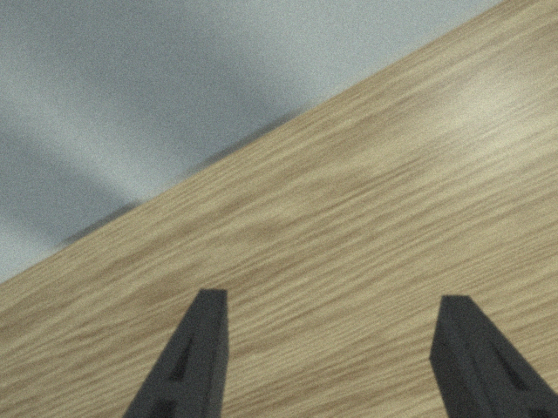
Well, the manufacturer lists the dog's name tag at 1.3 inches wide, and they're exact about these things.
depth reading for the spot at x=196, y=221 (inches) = 32.3
